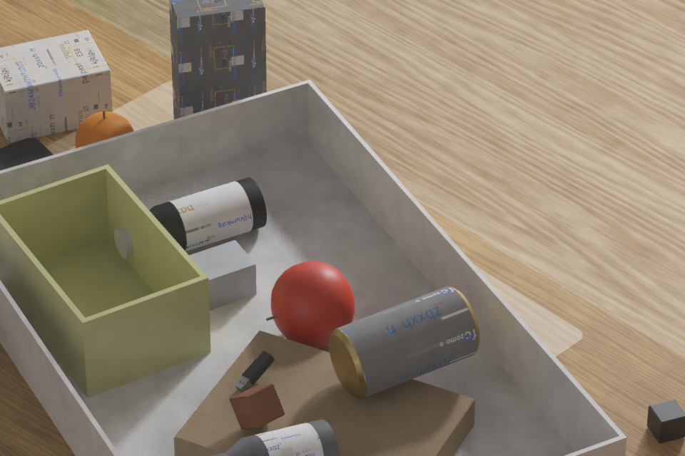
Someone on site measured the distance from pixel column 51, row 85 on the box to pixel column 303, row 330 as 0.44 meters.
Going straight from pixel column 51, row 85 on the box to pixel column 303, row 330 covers 0.44 meters.
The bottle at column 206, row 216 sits 2.85 meters from the camera.
